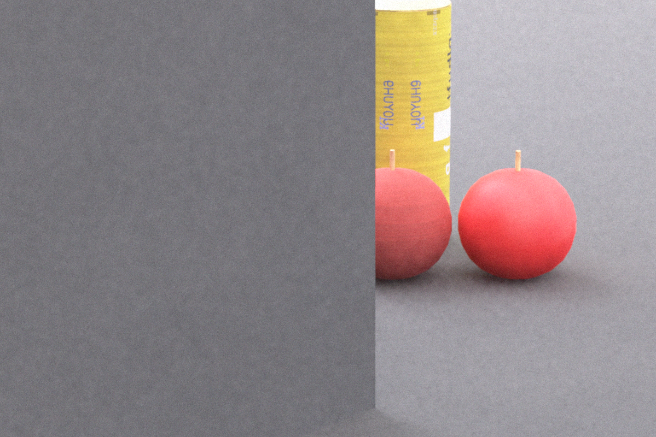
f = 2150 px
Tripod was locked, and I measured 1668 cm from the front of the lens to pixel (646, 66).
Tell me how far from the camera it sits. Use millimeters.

About 1668 millimeters, going by the photo. Is 1668 cm a typo?

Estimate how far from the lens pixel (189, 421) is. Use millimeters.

818 millimeters

